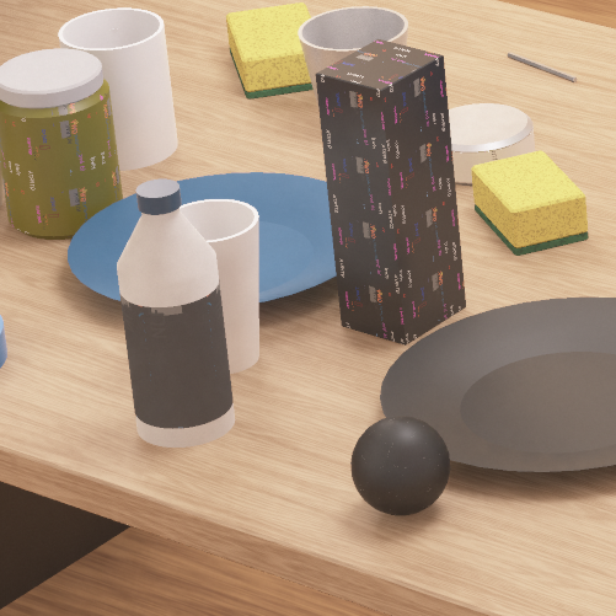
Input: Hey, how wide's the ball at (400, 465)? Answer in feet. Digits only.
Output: 0.2
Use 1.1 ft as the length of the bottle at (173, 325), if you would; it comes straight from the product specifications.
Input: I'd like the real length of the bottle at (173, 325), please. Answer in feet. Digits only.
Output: 1.1
